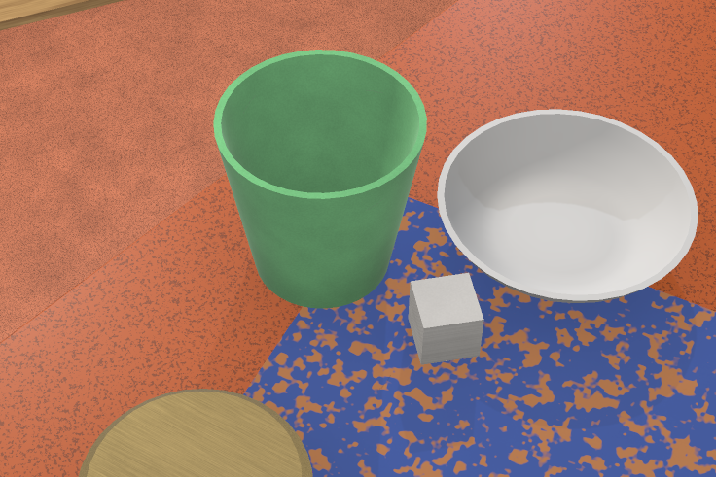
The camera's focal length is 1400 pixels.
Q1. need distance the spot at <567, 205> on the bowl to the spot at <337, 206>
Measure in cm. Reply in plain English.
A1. As the crow flies, the spot at <567, 205> on the bowl to the spot at <337, 206> is 14 cm.

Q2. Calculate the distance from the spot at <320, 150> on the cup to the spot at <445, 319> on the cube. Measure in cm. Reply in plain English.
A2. Going straight from the spot at <320, 150> on the cup to the spot at <445, 319> on the cube covers 10 cm.

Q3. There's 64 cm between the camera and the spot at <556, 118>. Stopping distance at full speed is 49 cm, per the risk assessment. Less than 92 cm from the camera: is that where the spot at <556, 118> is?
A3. yes

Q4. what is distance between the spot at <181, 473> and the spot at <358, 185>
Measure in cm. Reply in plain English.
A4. Measured point to point, the spot at <181, 473> and the spot at <358, 185> are 17 cm apart.

